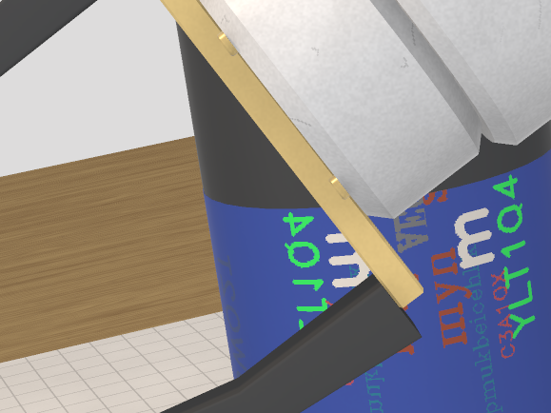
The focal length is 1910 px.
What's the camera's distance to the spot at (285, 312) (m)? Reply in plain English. Its depth is about 0.452 m.
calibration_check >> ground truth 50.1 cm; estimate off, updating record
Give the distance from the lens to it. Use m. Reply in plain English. The depth is 0.501 m.
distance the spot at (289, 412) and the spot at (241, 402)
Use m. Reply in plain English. Straight line: 0.011 m.
